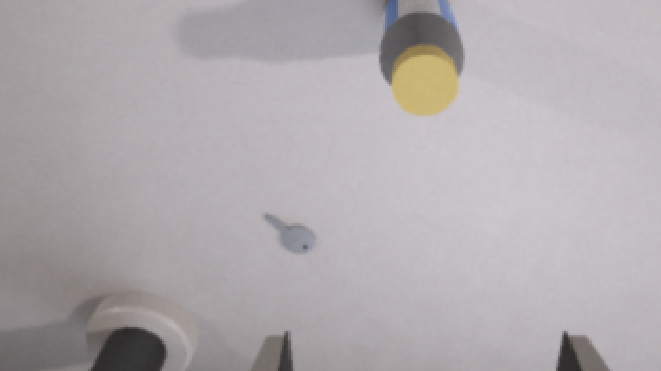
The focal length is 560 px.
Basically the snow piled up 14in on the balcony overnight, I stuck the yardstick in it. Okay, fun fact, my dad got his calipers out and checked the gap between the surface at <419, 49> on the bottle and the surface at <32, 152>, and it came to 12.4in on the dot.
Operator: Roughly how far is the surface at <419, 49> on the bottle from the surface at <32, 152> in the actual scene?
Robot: 12.4in.
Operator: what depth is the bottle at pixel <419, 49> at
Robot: 9.7in.
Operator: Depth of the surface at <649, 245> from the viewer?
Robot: 16.4in.
